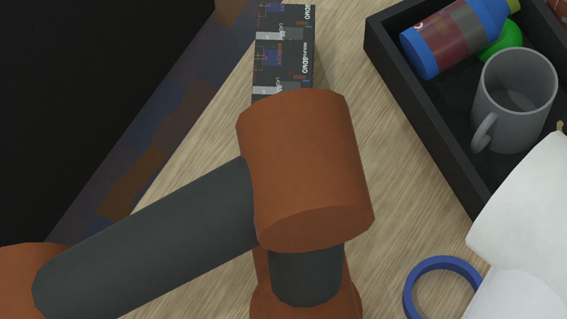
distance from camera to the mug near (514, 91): 150.7 centimeters.
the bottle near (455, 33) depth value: 142.2 centimeters.
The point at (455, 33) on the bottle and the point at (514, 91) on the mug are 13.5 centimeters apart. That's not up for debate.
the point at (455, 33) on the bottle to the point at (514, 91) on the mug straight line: 13.5 centimeters.
